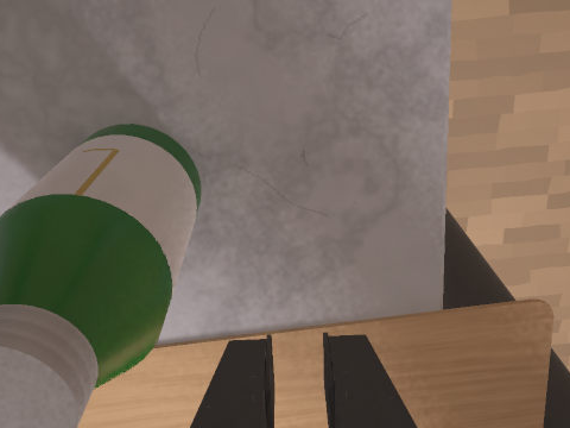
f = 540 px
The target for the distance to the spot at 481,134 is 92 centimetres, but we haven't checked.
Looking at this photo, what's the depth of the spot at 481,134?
100.8 centimetres.
